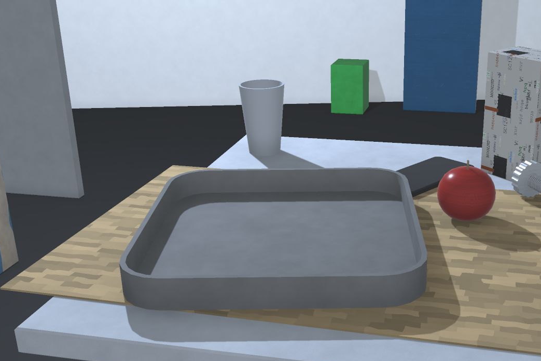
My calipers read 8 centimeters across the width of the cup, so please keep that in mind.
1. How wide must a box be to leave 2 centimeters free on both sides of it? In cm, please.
12
